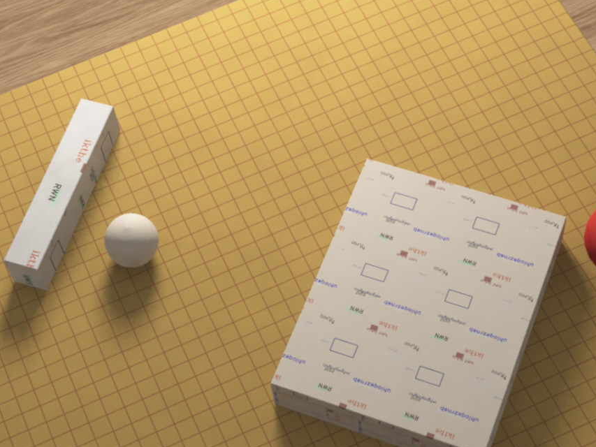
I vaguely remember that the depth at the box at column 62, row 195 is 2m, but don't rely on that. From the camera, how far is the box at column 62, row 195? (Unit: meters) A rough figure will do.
1.5m
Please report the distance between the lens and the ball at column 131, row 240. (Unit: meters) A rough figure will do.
1.4m
